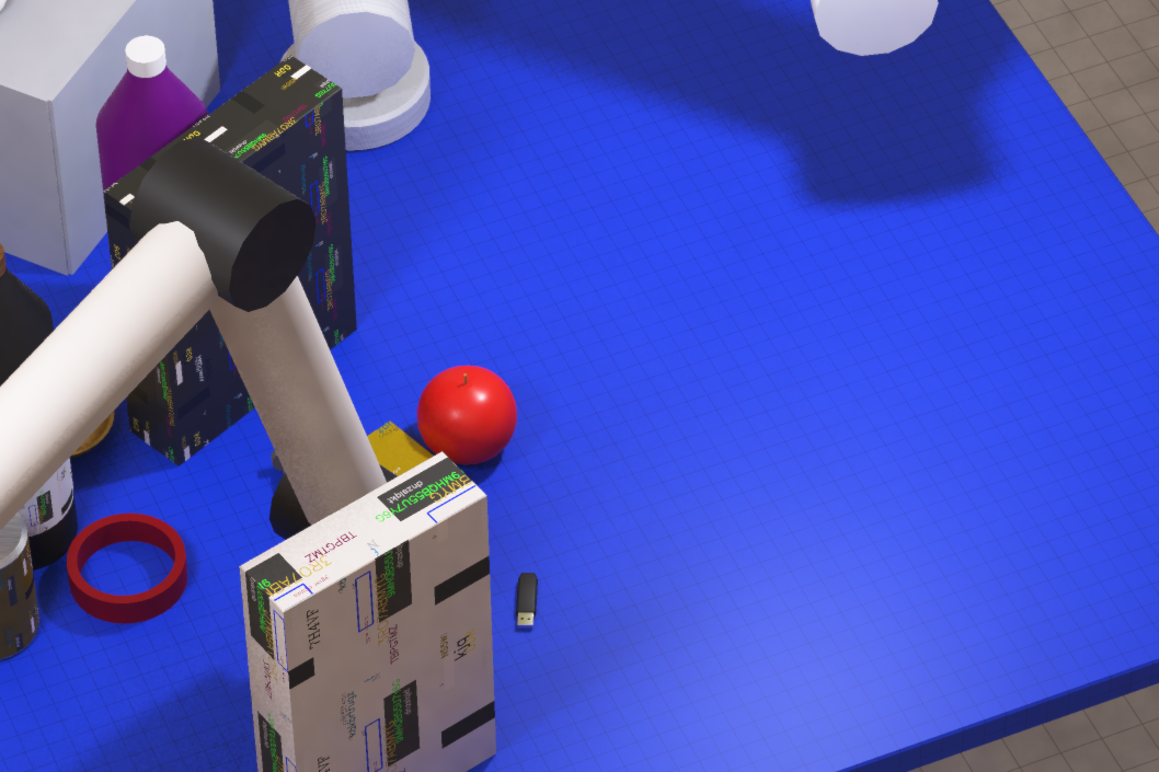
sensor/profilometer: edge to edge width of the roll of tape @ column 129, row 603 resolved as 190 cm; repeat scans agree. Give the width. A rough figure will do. Roughly 9 cm. The 190 cm figure must have the wrong number or unit.
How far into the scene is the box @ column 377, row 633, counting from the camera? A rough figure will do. 369 cm.
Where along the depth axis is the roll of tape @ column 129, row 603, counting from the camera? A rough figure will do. Maybe 397 cm.
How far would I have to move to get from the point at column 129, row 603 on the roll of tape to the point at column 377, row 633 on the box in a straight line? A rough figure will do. Close to 34 cm.
